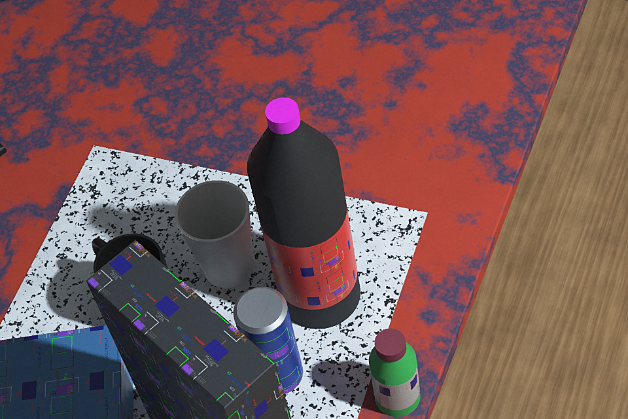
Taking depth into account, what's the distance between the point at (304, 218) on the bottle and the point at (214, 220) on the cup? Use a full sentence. The Euclidean distance from the point at (304, 218) on the bottle to the point at (214, 220) on the cup measures 0.7 feet.
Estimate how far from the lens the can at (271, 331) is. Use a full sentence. Along the camera's viewing axis, the can at (271, 331) is 4.3 feet out.
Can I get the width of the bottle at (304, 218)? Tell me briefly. The bottle at (304, 218) measures 0.3 feet across.
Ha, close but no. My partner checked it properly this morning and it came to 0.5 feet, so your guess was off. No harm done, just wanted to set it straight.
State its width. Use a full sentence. The physical width of the bottle at (304, 218) comes out to 0.5 feet.
